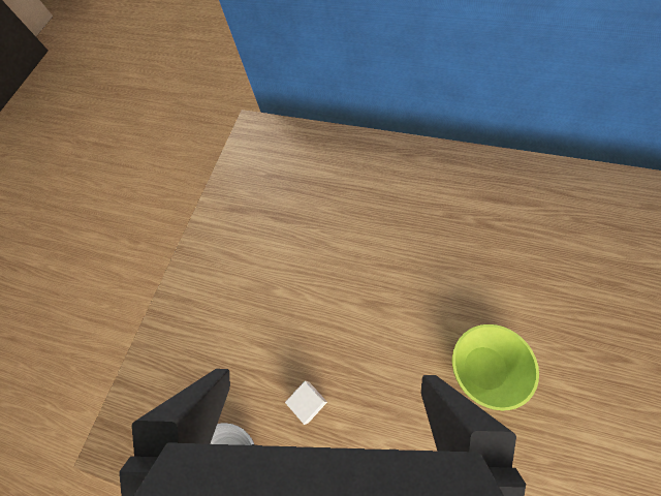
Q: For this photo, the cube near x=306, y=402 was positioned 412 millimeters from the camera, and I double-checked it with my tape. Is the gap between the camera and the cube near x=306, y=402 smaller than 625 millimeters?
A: yes
